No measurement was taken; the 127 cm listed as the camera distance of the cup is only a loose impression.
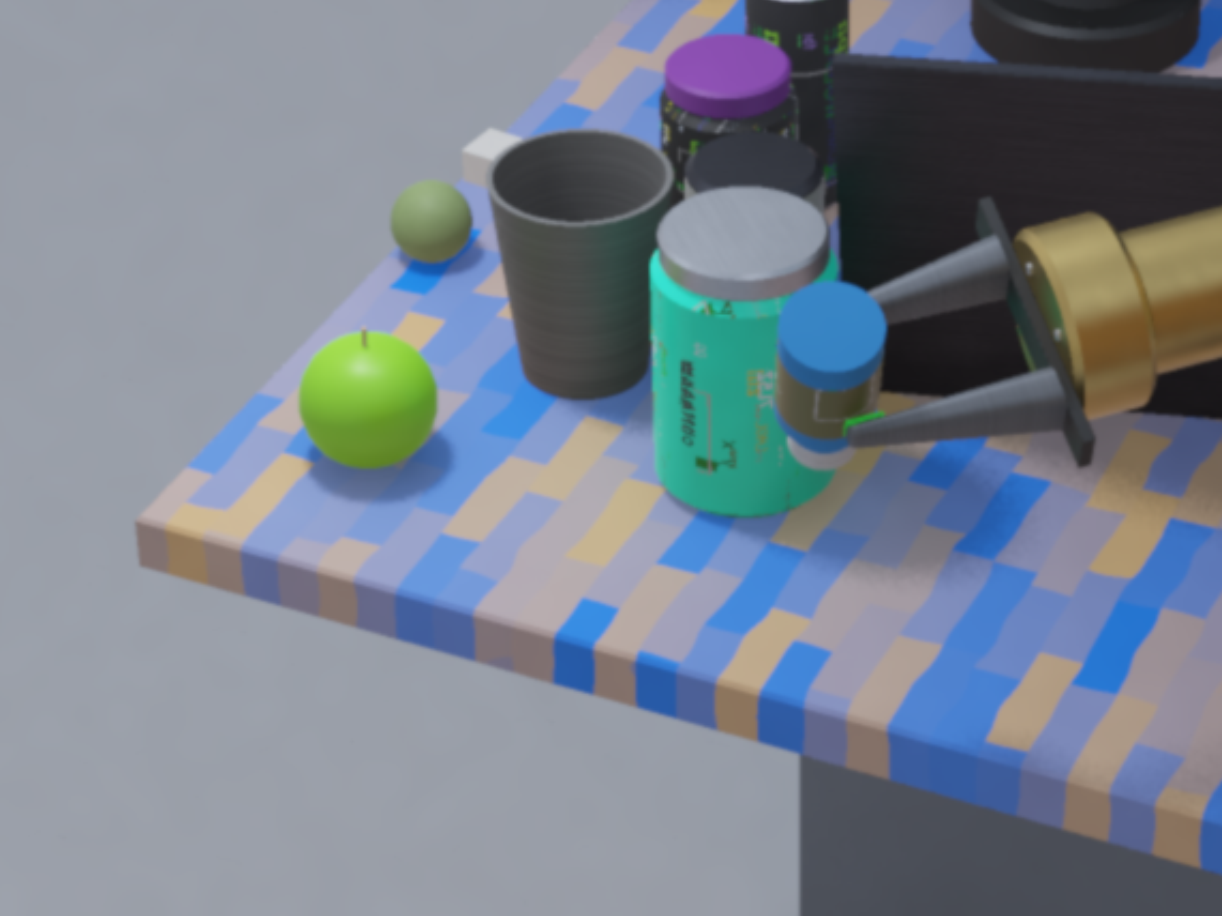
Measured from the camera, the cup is 199 cm away.
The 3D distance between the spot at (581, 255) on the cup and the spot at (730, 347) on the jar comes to 12 cm.
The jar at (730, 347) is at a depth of 190 cm.
